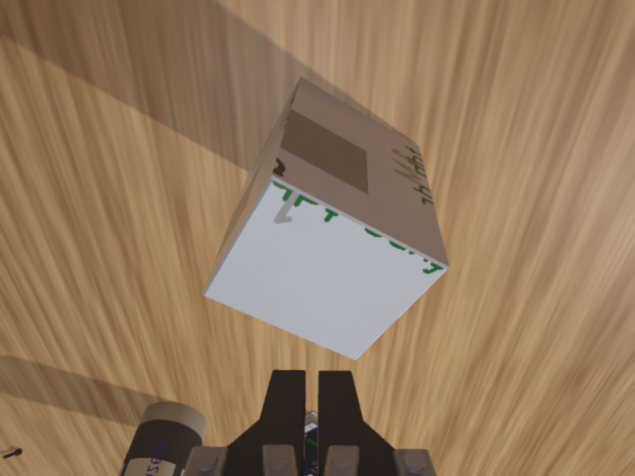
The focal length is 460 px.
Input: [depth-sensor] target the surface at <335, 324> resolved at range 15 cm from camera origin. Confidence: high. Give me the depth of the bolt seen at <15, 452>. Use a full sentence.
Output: The distance between the lens and the bolt seen at <15, 452> is 37.8 cm.
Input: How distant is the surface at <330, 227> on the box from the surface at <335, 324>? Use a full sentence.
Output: From the surface at <330, 227> on the box to the surface at <335, 324> it is 3.9 cm.
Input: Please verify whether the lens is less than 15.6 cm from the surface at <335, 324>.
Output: yes
